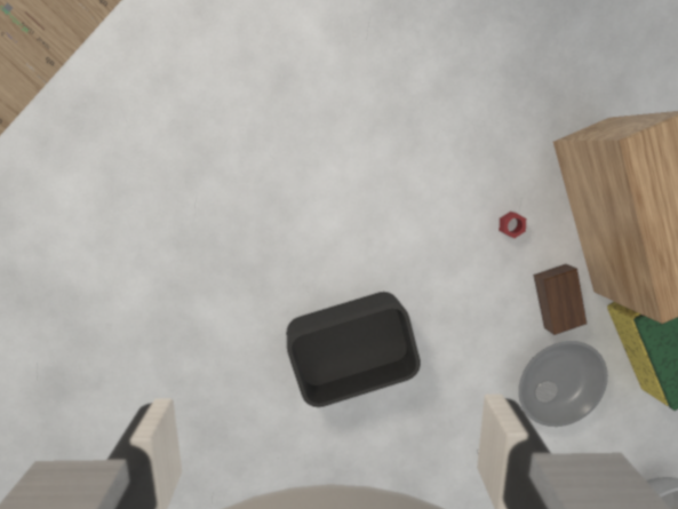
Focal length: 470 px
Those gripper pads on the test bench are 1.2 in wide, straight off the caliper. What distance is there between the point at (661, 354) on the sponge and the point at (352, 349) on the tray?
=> about 10.3 in
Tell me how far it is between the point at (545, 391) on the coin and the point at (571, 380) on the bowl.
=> about 1.1 in
